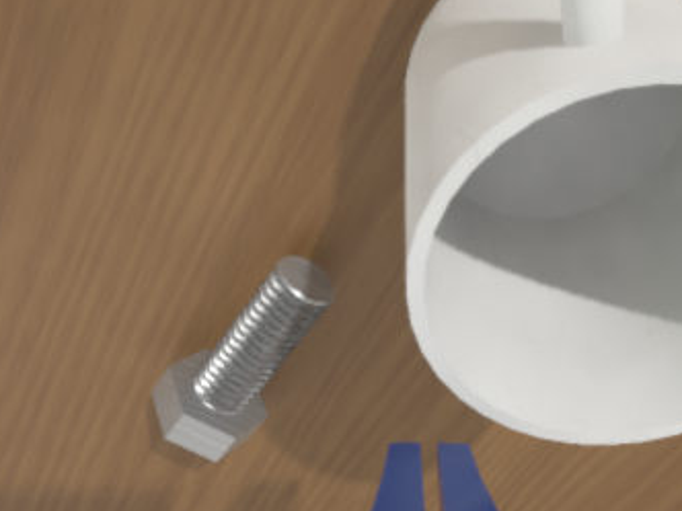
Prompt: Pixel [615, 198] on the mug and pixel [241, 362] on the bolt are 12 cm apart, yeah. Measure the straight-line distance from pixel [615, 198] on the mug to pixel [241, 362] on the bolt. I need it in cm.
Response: 12 cm

